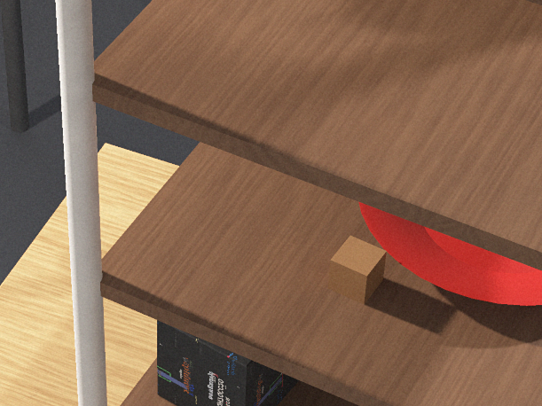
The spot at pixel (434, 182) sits 84.8cm from the camera.
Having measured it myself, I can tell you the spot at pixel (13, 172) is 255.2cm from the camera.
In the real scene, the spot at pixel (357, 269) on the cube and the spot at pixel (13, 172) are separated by 163.4cm, point to point.
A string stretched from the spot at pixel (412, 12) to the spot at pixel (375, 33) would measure 2.8cm.
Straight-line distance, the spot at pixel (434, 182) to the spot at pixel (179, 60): 15.3cm.
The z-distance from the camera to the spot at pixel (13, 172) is 255.2cm.
